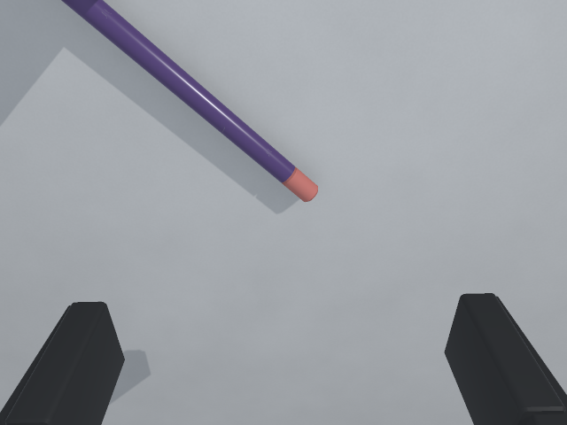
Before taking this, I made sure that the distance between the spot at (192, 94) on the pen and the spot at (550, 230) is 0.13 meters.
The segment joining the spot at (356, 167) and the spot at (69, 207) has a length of 0.1 meters.
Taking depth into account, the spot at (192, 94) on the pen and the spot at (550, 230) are 0.13 meters apart.
